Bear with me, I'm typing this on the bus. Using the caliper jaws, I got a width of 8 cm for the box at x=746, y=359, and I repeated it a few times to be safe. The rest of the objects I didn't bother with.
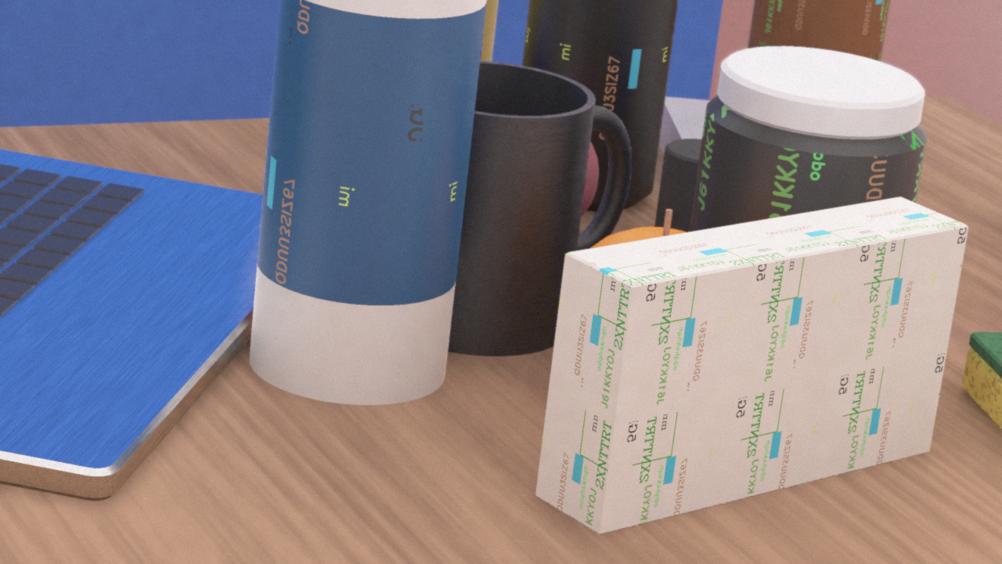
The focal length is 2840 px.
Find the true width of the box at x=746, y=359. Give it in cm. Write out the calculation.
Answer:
Real size ~ 8.0 cm (from the question)
There's nothing to calculate: the width is 8.0 cm.
